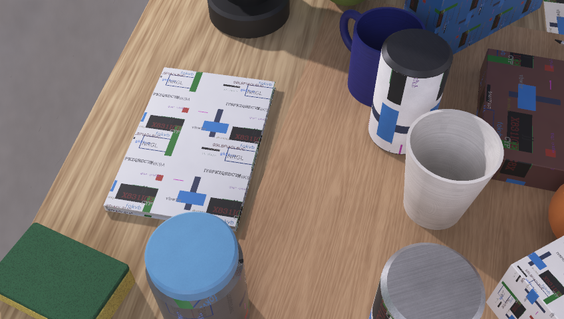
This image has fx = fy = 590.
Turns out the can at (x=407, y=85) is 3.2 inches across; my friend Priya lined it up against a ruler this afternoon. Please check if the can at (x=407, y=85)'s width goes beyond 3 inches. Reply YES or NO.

YES

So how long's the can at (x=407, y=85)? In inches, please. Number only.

6.6

